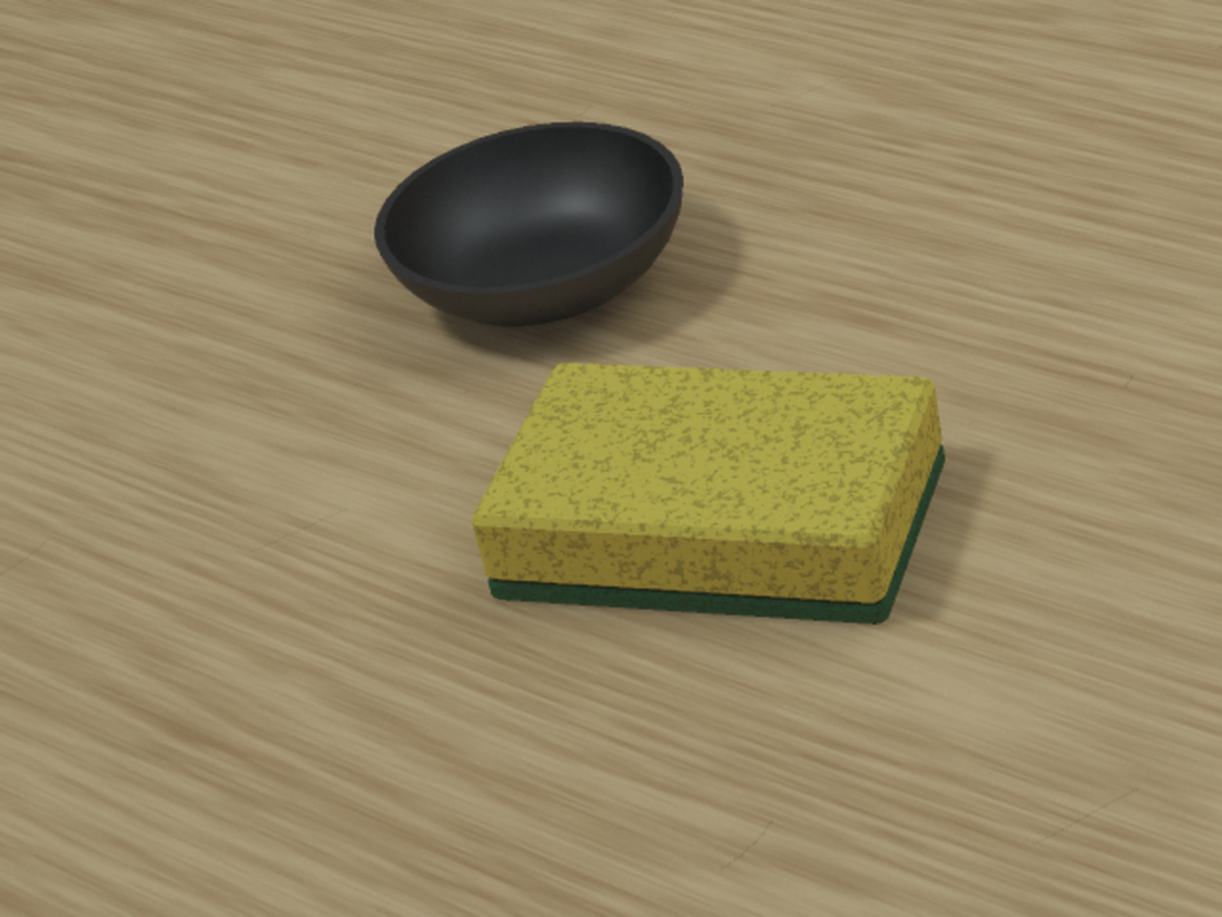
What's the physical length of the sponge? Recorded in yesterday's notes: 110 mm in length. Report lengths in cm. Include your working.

True span = 11.0 cm (your figure)
So the length is 11.0 cm.
